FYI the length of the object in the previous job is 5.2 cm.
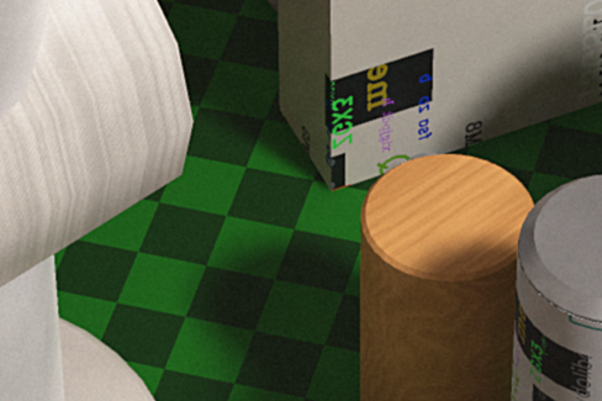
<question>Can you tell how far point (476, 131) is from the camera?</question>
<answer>128.1 cm</answer>
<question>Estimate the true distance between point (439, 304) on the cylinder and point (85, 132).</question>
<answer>16 cm</answer>
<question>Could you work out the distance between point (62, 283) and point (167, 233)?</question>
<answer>3.7 cm</answer>
